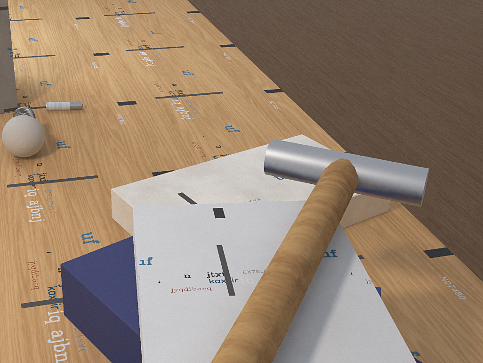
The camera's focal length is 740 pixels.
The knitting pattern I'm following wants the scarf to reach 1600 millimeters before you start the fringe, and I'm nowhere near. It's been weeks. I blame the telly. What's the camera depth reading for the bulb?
782 millimeters
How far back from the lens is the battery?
922 millimeters
